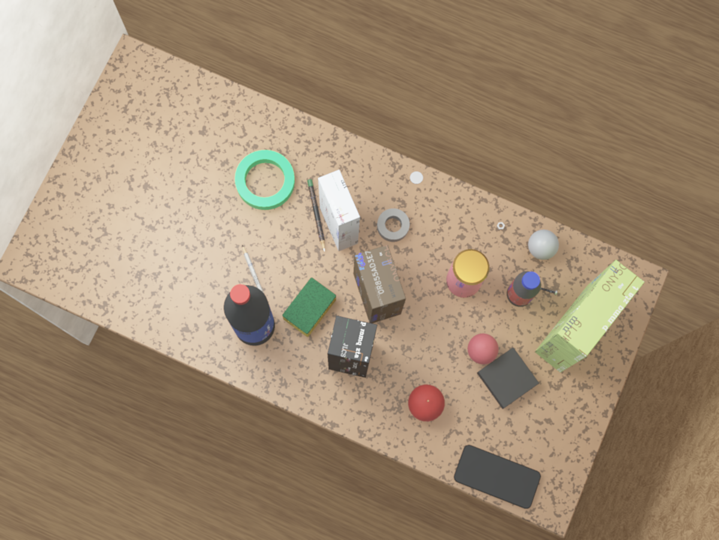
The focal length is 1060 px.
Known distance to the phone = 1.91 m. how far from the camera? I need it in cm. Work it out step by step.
Distance = 191.0 cm (as stated)
There's nothing to calculate: the depth is 191.0 cm.
